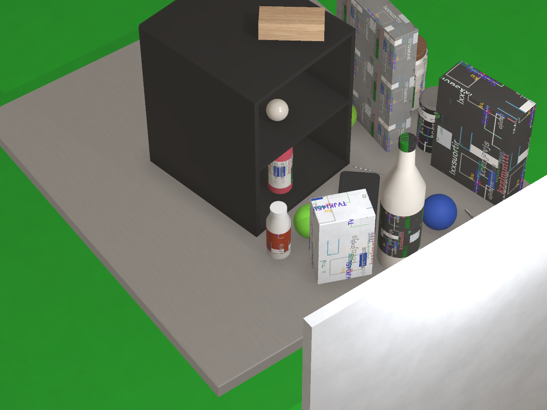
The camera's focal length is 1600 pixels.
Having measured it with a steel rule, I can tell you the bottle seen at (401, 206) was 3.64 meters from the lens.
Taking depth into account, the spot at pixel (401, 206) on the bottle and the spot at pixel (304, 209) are 0.3 meters apart.
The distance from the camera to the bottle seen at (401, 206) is 3.64 meters.
